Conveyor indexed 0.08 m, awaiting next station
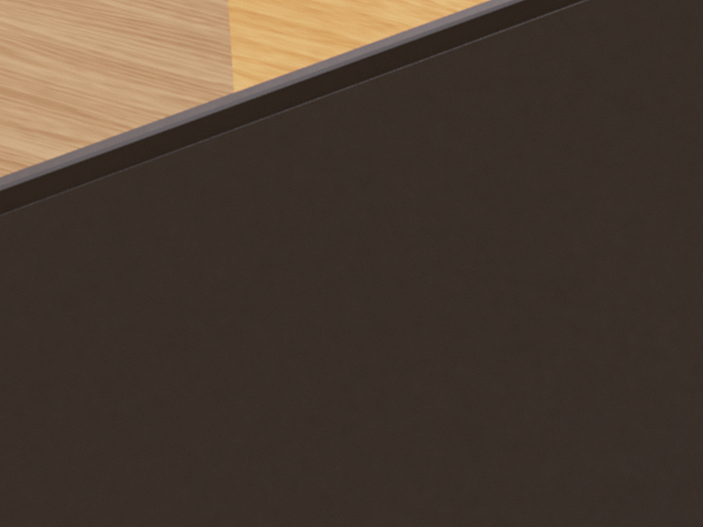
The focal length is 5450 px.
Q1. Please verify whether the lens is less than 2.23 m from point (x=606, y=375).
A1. yes

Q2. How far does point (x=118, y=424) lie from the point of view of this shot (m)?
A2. 1.76

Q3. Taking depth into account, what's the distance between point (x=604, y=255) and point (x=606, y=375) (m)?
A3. 0.05

